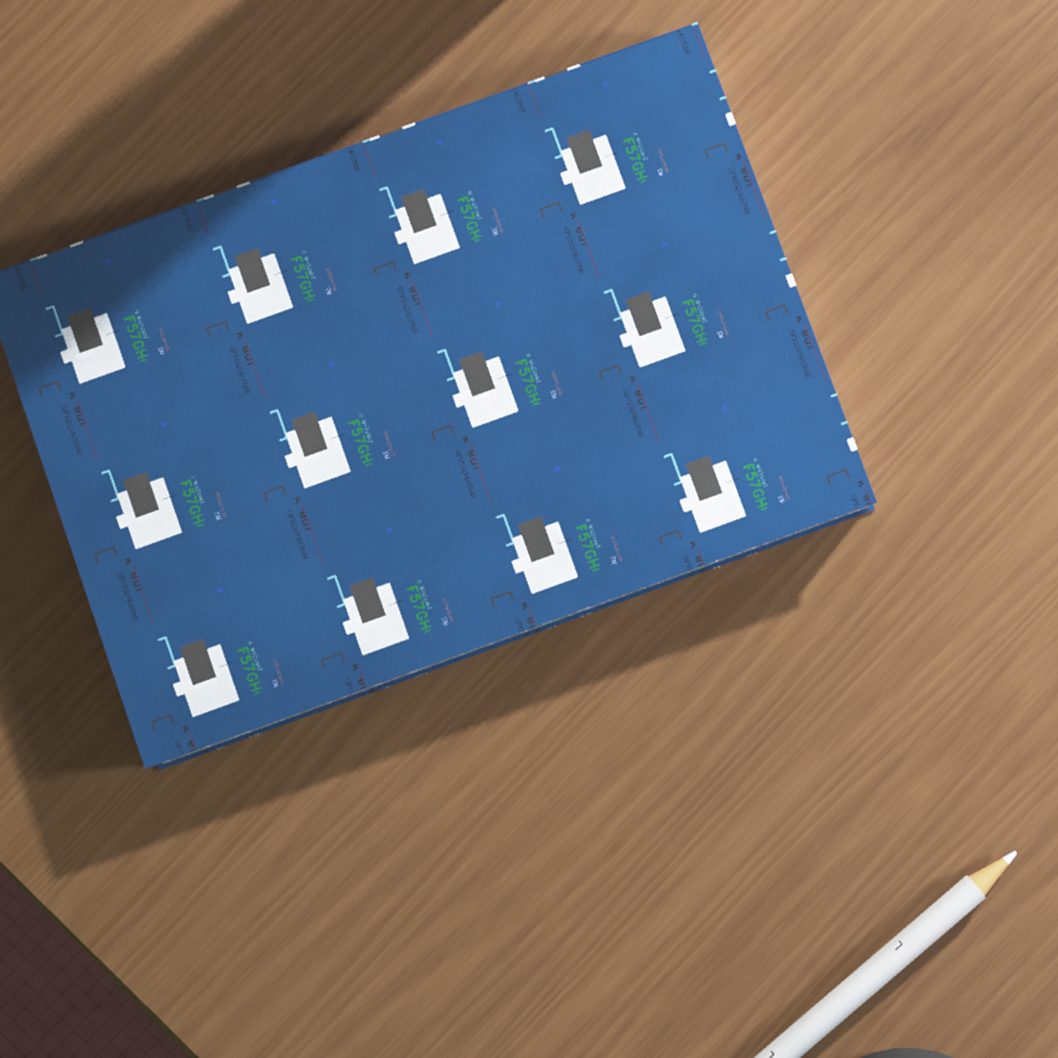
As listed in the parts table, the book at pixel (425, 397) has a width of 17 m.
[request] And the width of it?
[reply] Roughly 16.6 centimetres. The 17 m figure must have the wrong number or unit.
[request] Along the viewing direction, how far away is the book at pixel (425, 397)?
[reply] 81.5 centimetres.
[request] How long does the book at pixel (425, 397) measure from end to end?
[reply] 24.1 centimetres.
